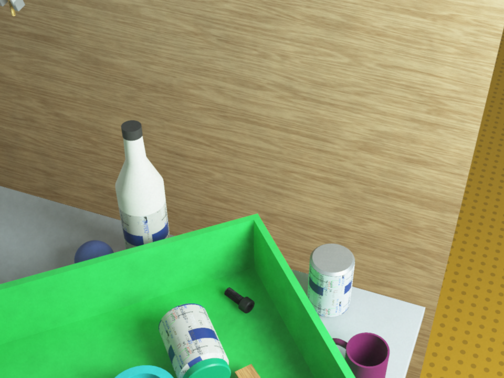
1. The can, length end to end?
It's 12.6 cm long.
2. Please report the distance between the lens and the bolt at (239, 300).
The depth is 122.2 cm.
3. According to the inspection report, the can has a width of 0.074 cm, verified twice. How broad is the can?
It looks closer to 7 cm, so I'd double-check that 0.074 cm.
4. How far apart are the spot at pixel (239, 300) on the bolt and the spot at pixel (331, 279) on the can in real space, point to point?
I get 16.8 cm.
